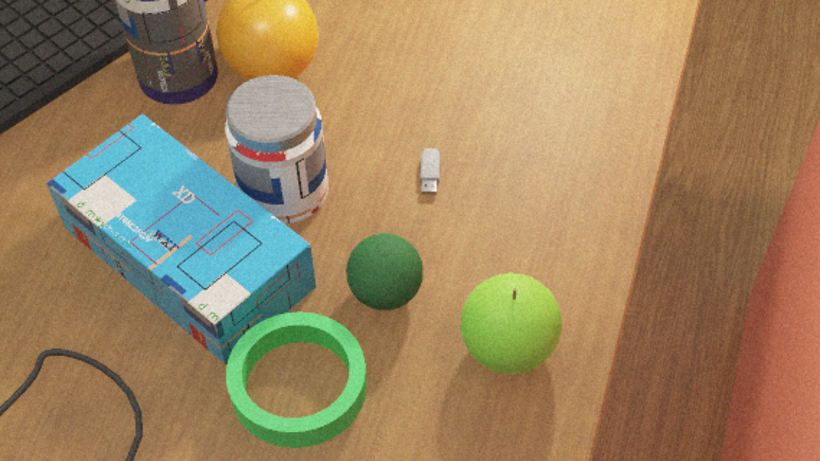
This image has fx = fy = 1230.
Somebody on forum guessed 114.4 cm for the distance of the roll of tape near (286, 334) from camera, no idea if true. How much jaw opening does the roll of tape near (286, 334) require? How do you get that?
Distance from the camera ≈ 86.4 cm
Opposite edges: (226, 380), (365, 380)
Apparent size = 365 - 226 = 139 px
Actual size = distance from the camera * apparent size / focal length = 86.4 * 139 / 1230 = 9.8 cm
